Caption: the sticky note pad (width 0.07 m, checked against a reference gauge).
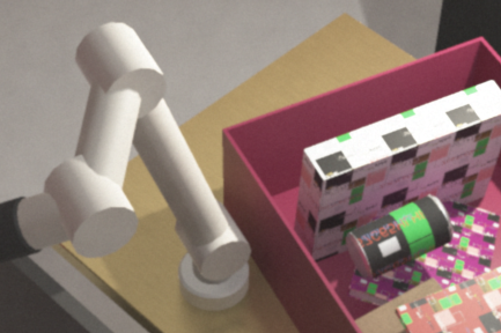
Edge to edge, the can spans 0.06 m.
